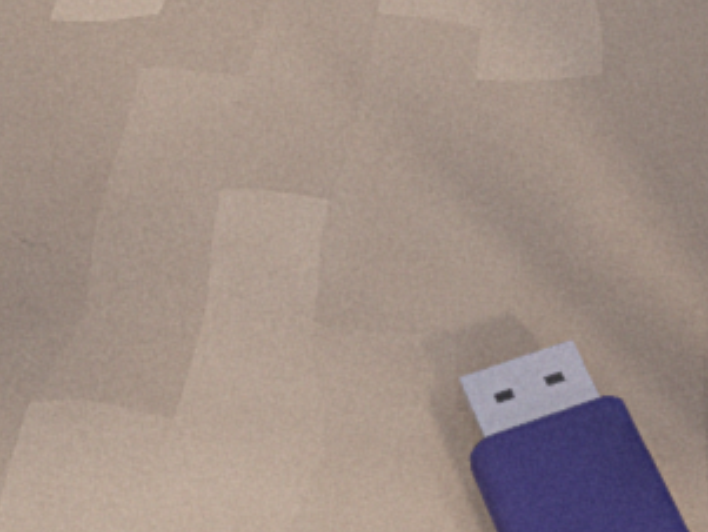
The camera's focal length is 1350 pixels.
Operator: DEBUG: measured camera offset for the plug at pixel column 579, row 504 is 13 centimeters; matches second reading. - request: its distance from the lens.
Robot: 13 centimeters.
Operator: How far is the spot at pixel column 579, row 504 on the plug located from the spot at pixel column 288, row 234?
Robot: About 5 centimeters.
